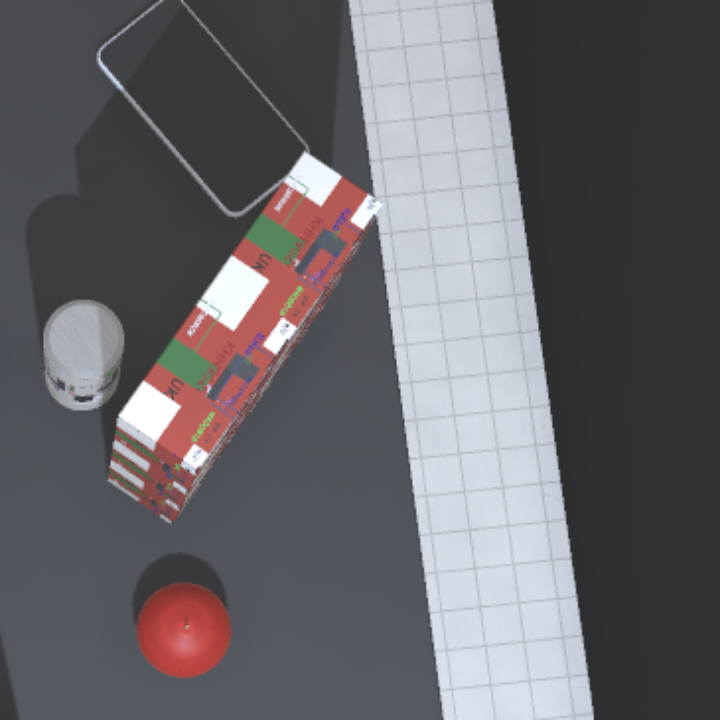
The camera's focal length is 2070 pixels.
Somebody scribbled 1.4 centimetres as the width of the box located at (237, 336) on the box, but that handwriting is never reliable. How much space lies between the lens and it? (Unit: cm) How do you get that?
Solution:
True size ≈ 5.9 cm
Edge pixels: (195, 307), (280, 366)
Size in the image = √((280 − 195)² + (366 − 307)²) = 103 px
Depth = focal length × true size ÷ size in the image = 2070 × 5.9 ÷ 103 = 118.6 cm
